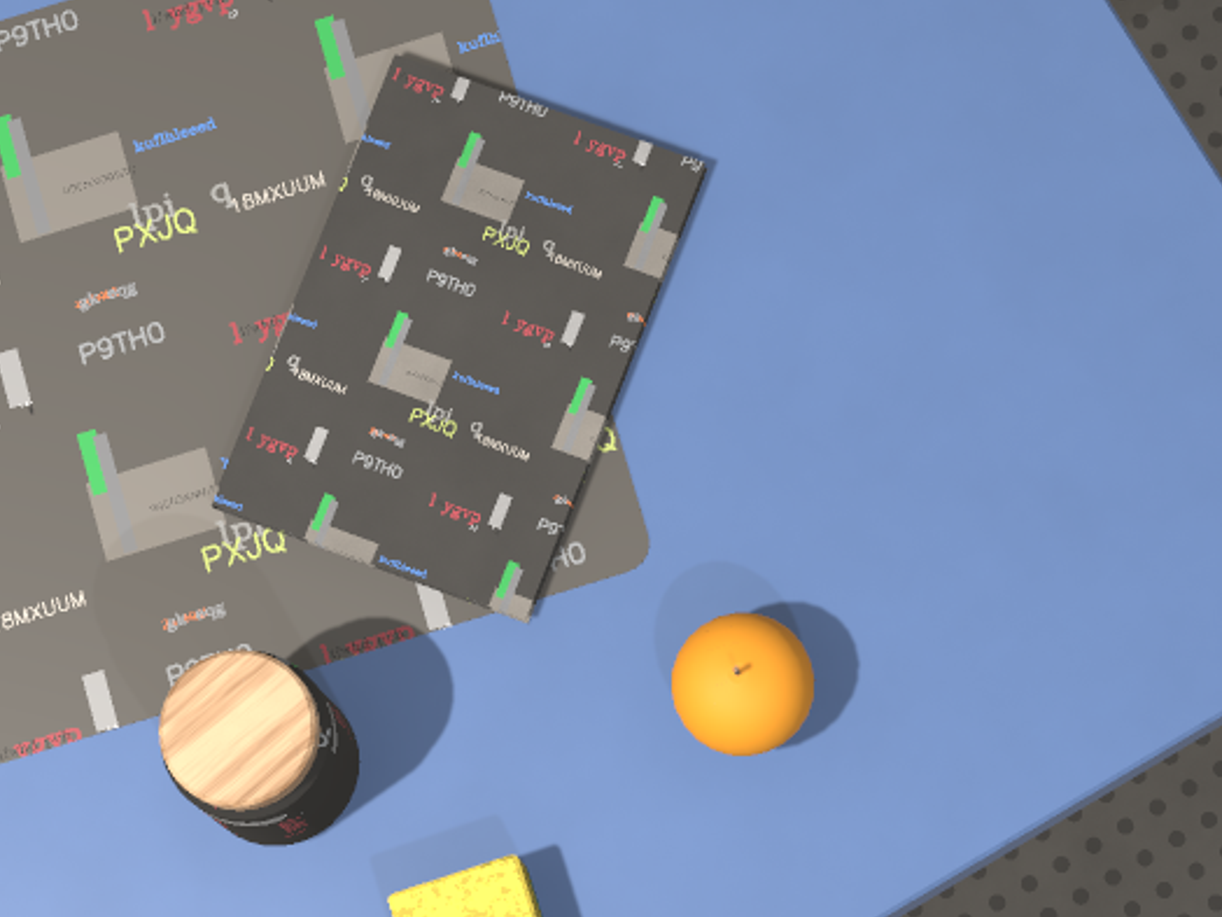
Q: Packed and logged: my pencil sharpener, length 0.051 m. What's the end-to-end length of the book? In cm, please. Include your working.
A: Distance from the camera ≈ 223.6 cm
Opposite edges: (369, 564), (549, 108)
Apparent size = √((549 - 369)² + (564 - 108)²) = 490 px
Focal length ≈ 4910 px
Actual size = distance from the camera × apparent size / focal length = 223.6 × 490 / 4910 = 22.3 cm
